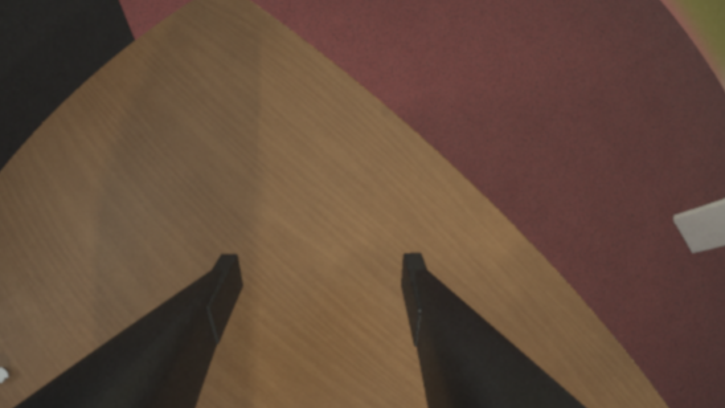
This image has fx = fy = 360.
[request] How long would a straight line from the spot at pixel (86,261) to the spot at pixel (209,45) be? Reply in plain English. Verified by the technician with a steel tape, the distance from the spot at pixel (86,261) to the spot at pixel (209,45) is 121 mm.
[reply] Straight line: 121 mm.
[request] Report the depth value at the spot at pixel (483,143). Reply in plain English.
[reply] The depth is 1206 mm.
